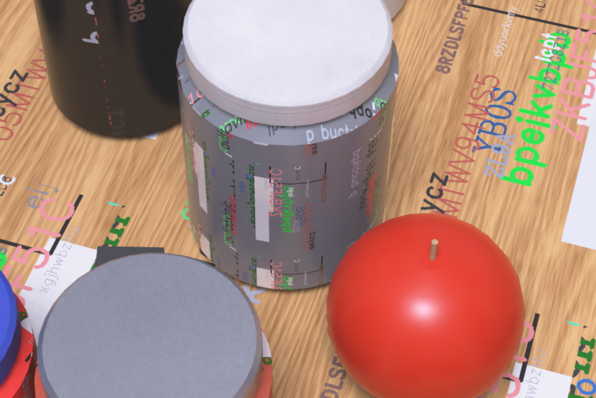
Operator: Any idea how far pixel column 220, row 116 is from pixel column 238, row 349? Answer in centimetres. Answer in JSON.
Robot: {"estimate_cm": 10.1}
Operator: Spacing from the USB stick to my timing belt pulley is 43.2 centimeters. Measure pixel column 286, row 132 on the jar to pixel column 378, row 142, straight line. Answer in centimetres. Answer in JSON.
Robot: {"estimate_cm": 4.7}
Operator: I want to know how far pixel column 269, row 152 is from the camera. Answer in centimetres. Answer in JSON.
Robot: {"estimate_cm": 53.4}
